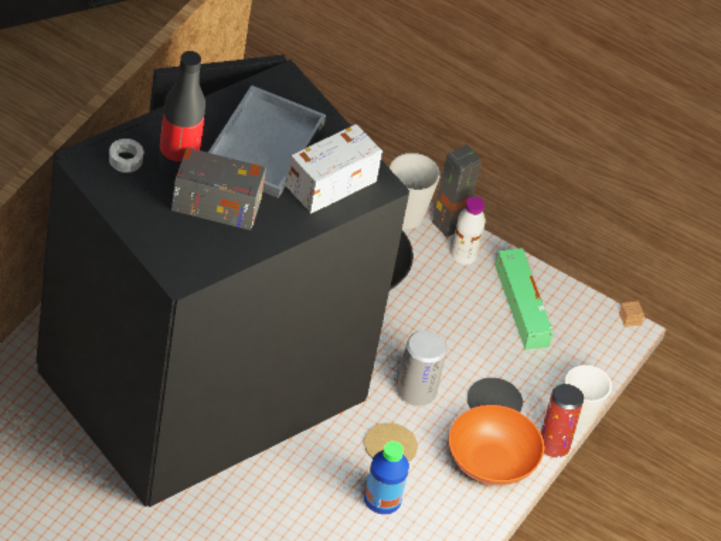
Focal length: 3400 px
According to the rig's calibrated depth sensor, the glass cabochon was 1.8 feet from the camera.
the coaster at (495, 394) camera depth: 18.2 feet
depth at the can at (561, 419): 17.7 feet
